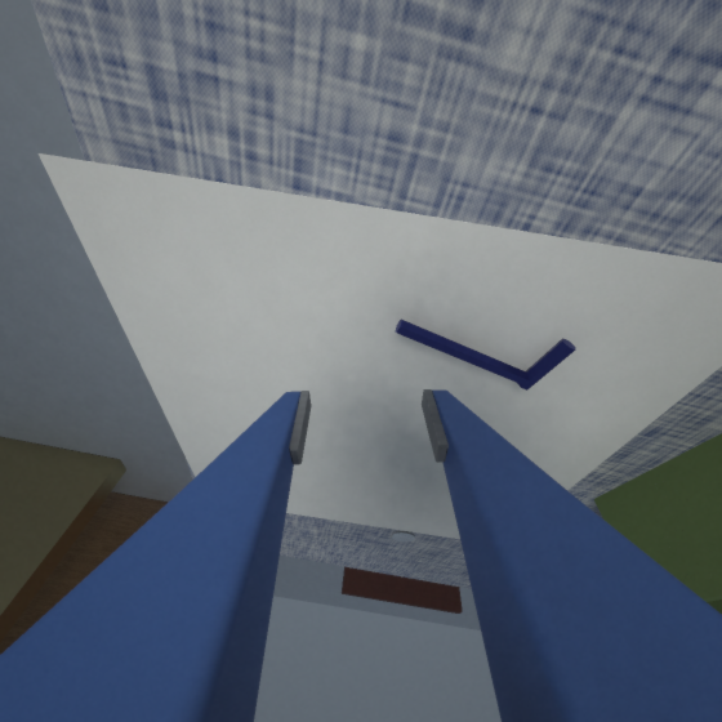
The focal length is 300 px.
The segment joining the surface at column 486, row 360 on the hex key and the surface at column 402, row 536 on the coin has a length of 10 in.
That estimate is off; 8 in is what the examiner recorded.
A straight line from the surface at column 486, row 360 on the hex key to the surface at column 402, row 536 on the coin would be 8 in long.
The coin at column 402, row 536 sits 10 in from the camera.
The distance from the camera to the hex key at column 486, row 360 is 5 in.
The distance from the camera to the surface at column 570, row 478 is 7 in.
